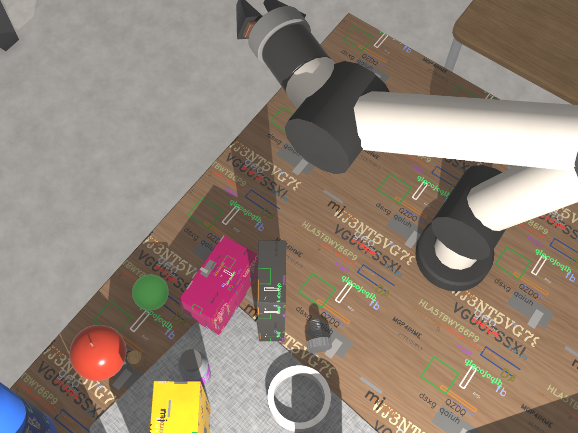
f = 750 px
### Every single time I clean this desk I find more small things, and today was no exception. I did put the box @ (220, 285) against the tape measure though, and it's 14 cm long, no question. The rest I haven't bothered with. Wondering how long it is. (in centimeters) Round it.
14 cm, as you mentioned.

